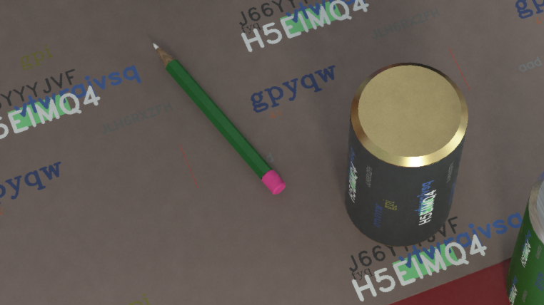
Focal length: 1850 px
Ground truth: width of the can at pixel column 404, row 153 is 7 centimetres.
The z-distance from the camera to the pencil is 126 centimetres.
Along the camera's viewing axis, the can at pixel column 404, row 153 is 112 centimetres out.
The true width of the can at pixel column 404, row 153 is 7 centimetres.
